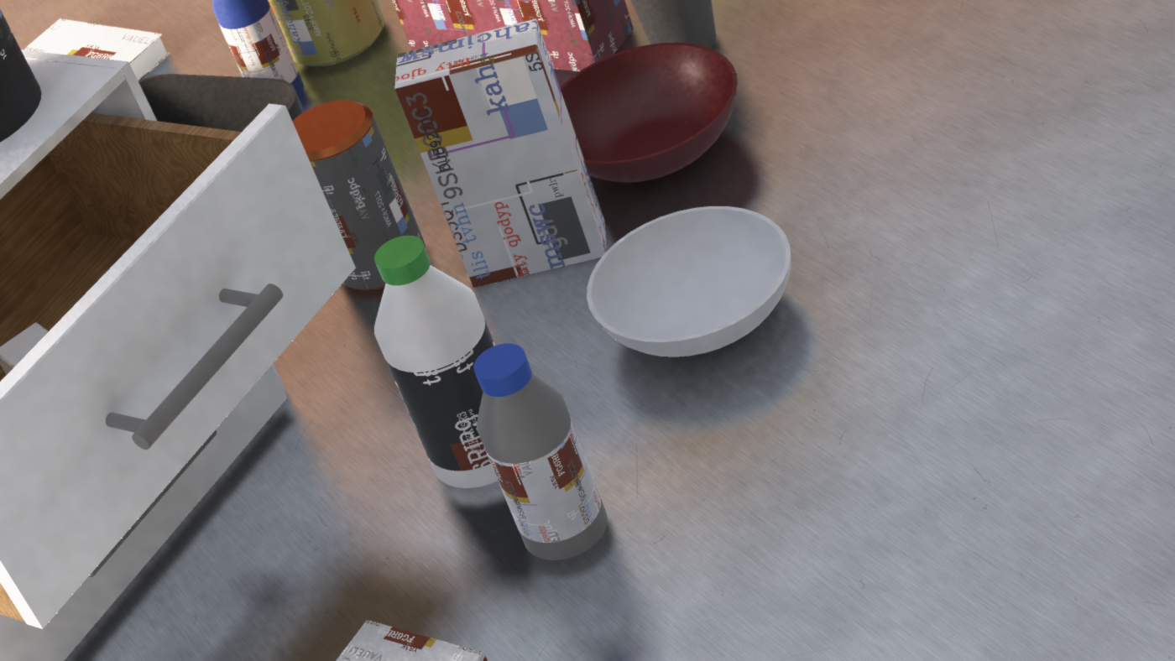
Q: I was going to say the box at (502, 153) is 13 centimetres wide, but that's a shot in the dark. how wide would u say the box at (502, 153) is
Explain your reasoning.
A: Distance ≈ 146.0 cm
Edges: (431, 178), (573, 130)
Span in pixels = √((573 − 431)² + (178 − 130)²) = 150 px
Focal length ≈ 2230 px
True span = distance × span in pixels / focal length = 146.0 × 150 / 2230 = 9.8 cm
